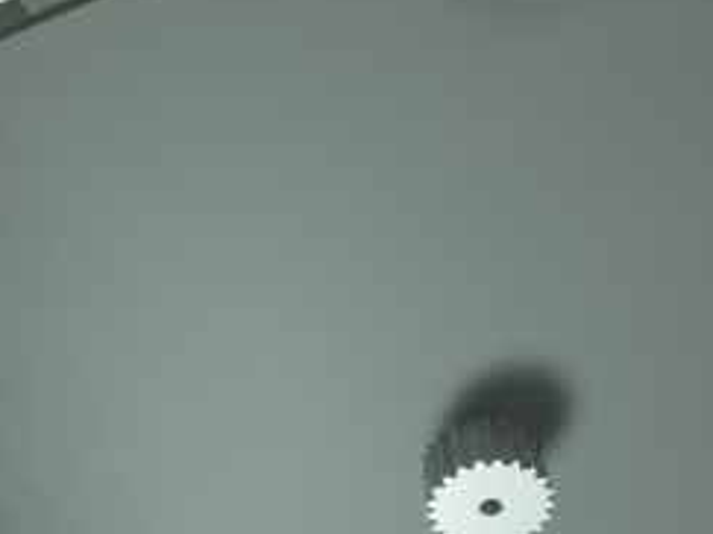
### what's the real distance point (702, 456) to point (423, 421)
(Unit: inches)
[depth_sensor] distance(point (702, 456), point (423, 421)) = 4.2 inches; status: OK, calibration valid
4.2 inches

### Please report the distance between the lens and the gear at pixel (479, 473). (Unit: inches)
9.5 inches

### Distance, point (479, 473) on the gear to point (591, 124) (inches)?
4.5 inches

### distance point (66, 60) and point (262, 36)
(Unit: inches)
2.1 inches

